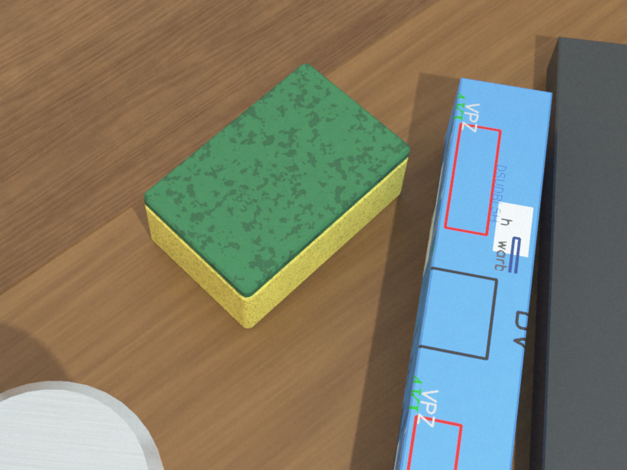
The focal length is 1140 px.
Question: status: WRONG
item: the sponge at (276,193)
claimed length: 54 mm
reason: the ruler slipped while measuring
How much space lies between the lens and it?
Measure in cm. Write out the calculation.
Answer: True span ≈ 9.8 cm
Endpoints: (185, 271), (365, 109)
Apparent span = √((365 - 185)² + (271 - 109)²) = 242 px
Distance = focal length × true span / apparent span = 1140 × 9.8 / 242 = 46.2 cm
